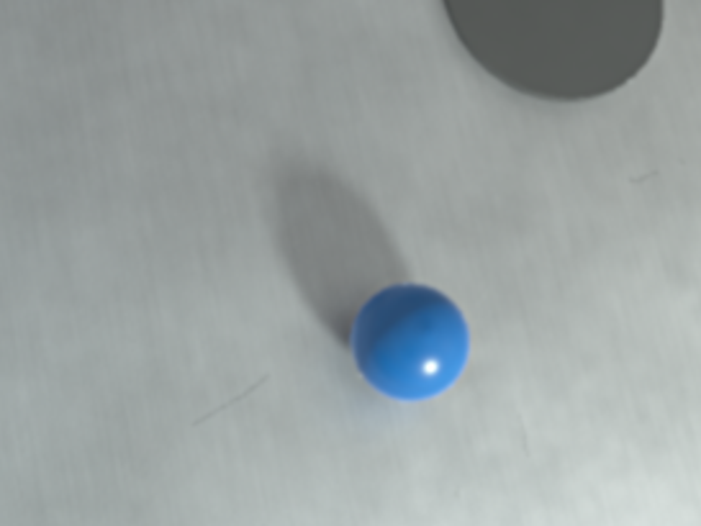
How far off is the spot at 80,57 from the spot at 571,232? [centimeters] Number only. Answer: 19.2
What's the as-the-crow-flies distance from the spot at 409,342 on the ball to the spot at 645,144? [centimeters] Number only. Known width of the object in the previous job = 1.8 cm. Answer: 14.8
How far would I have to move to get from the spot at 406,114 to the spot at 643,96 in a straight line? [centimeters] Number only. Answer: 10.2
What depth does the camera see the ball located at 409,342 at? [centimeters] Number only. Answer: 24.9
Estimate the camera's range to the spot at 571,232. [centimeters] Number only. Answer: 31.4
